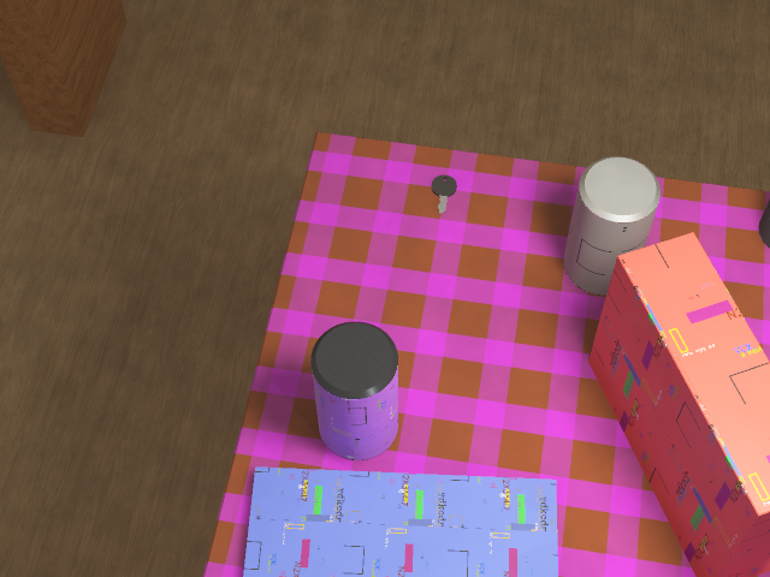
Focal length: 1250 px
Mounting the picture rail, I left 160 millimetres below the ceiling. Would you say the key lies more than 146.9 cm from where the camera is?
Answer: No.
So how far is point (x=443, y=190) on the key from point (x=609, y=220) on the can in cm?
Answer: 20.5 cm.
